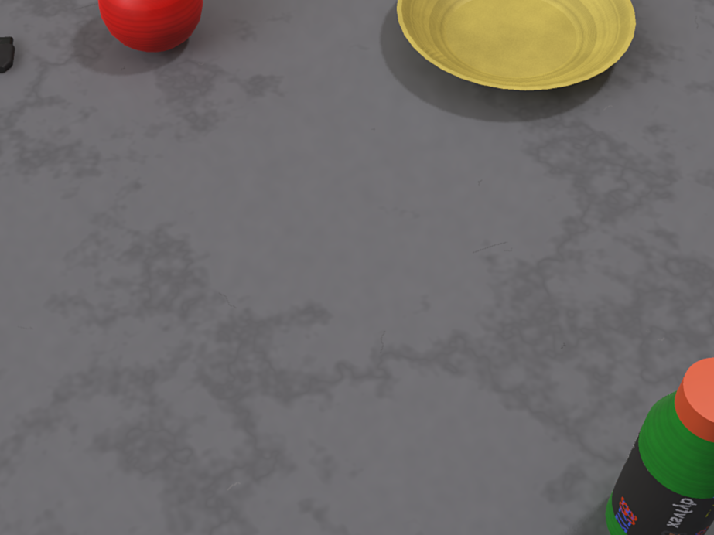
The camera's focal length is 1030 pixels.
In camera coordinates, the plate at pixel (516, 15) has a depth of 71 cm.
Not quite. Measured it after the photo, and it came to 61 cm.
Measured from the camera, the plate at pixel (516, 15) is 61 cm away.
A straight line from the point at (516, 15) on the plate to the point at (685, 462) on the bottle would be 34 cm long.
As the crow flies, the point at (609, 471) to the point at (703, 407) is 10 cm.
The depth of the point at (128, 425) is 44 cm.
